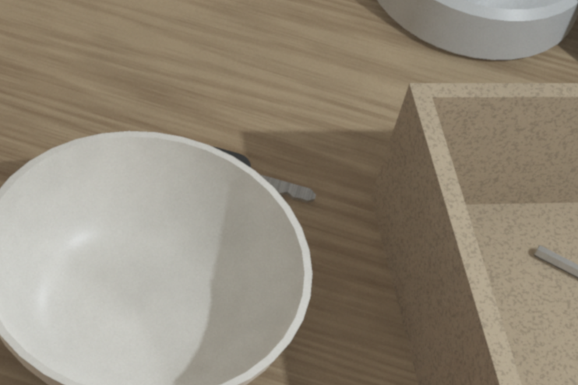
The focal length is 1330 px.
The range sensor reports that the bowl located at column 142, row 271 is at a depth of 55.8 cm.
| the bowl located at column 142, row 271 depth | 55.8 cm. |
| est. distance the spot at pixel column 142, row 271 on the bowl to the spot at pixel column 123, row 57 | 13.1 cm. |
